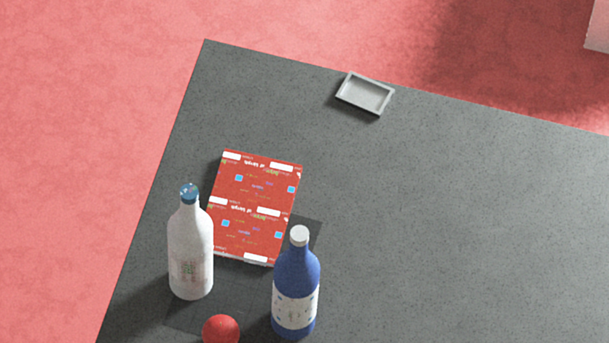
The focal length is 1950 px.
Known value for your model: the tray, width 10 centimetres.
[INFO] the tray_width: 10 centimetres
